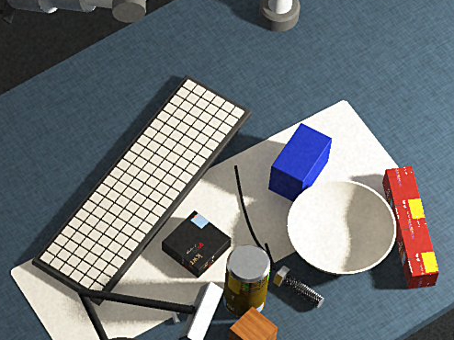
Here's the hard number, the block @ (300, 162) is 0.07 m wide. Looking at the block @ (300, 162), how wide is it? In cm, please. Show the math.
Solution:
Real span = 7.0 cm (given)
Answer: 7.0 cm
